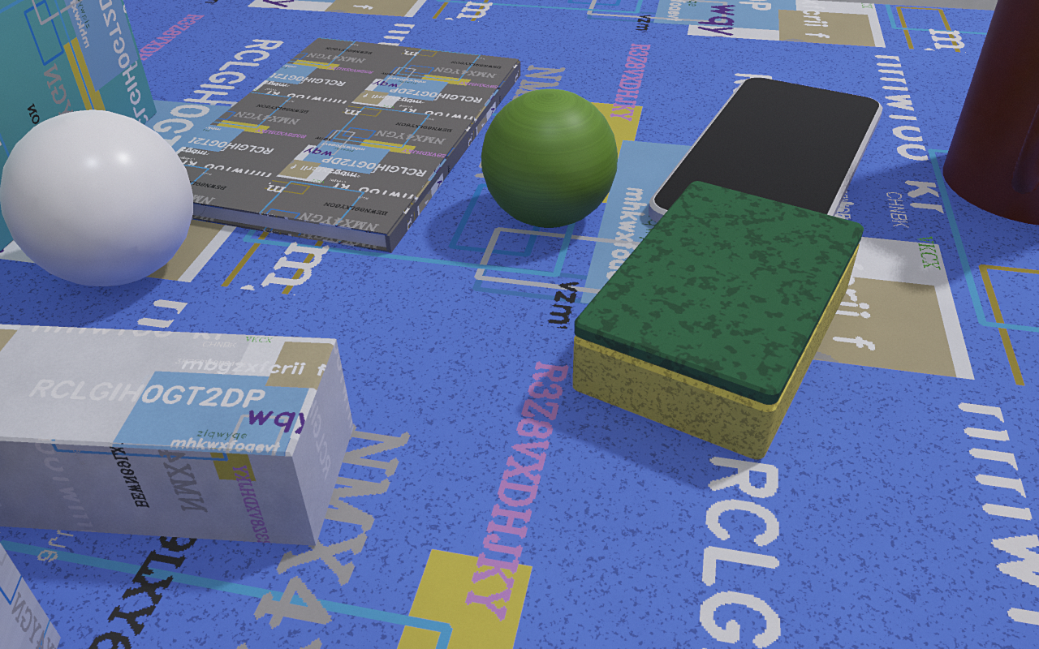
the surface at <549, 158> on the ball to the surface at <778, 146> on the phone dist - 13.5cm.
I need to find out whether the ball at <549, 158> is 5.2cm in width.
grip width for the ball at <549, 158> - 5.4cm.
